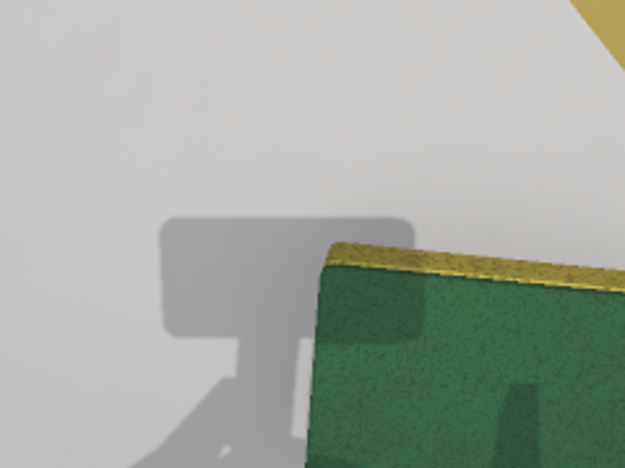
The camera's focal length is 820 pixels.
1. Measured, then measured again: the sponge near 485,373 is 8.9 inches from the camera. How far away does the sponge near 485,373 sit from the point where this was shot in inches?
8.9 inches
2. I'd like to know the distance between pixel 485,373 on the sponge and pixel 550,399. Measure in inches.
0.8 inches
